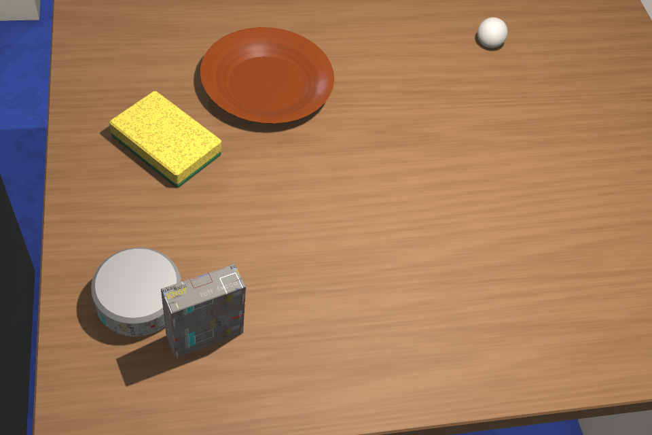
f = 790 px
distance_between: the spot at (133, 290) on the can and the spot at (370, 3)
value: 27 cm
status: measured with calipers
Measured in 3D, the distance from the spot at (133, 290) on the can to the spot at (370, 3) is 27 cm.
